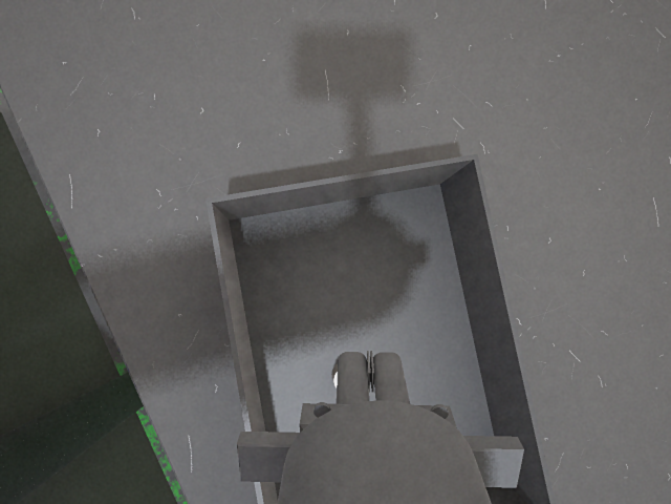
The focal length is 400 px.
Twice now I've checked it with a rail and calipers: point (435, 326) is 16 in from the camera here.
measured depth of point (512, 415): 14 in.
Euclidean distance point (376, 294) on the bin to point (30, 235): 45 in.
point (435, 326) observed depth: 16 in.
